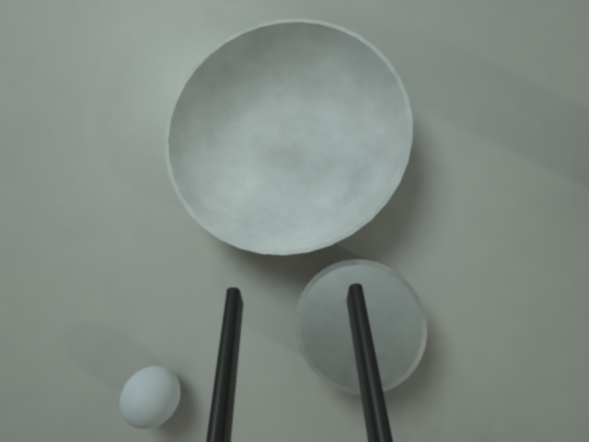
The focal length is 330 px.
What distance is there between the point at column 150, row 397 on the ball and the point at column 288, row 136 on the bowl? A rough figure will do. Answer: About 0.22 metres apart.
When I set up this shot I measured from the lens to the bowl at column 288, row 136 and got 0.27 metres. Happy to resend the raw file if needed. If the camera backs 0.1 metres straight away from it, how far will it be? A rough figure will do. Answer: That comes to 0.37 metres.
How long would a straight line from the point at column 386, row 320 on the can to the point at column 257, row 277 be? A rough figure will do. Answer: 0.1 metres
